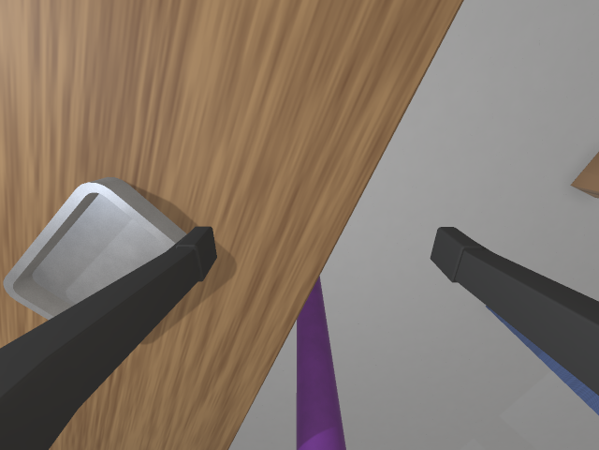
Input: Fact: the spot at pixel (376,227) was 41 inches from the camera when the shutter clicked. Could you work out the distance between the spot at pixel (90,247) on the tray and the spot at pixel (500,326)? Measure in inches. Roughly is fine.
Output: About 67 inches
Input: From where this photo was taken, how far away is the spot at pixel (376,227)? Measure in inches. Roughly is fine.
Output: 41 inches
